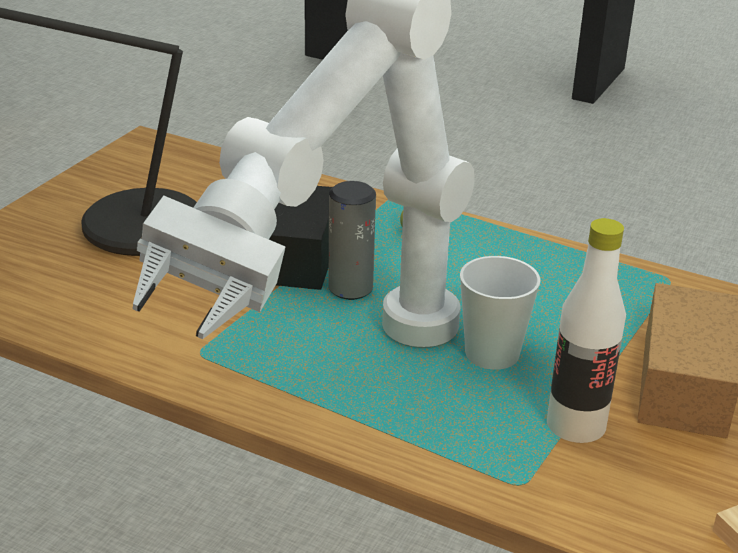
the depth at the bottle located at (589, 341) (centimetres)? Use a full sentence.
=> Relative to the camera, the bottle located at (589, 341) sits at a depth of 107.3 centimeters.
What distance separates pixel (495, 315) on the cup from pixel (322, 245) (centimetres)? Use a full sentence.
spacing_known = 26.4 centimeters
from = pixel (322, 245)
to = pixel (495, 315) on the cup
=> The distance from pixel (495, 315) on the cup to pixel (322, 245) is 26.4 centimeters.
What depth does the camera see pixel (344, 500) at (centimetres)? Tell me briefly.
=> Pixel (344, 500) sits 243.8 centimeters from the camera.
